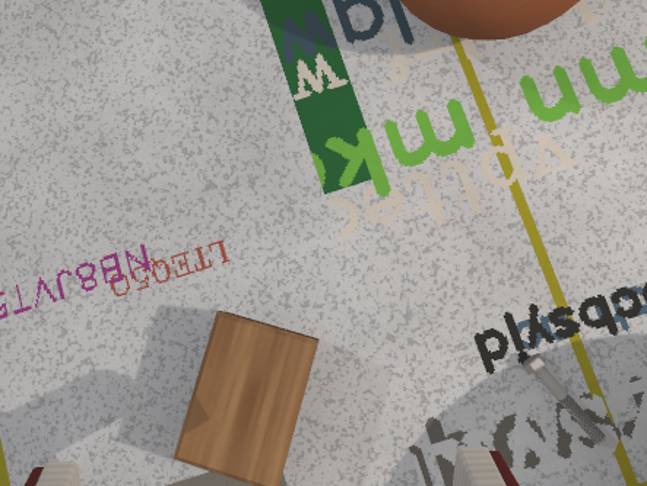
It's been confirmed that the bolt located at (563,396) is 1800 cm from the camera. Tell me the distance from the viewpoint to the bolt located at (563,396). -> About 19.2 cm, going by the photo. Is 1800 cm a typo?
